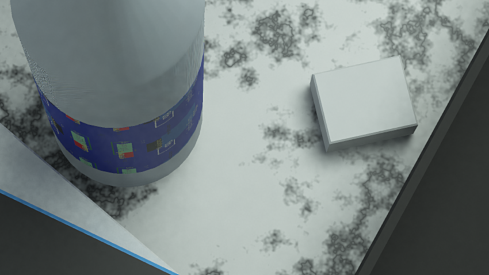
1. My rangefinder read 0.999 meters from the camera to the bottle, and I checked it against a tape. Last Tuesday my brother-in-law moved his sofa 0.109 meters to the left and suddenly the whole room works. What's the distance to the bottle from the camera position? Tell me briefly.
0.999 meters from the camera.
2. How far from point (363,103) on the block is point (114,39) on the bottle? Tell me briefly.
Straight line: 0.366 meters.
